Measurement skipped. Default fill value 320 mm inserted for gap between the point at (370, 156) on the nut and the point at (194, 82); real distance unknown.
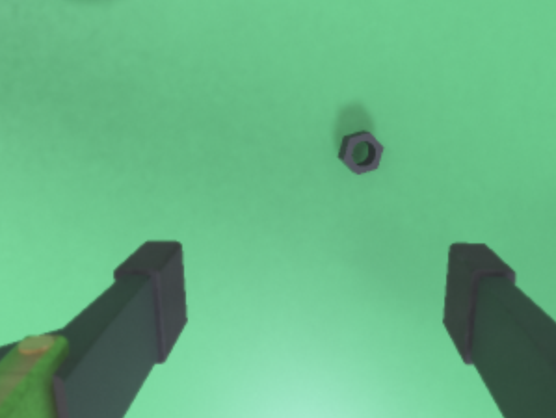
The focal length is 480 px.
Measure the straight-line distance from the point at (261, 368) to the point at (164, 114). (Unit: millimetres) 146 mm
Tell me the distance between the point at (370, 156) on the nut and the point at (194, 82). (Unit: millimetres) 94 mm
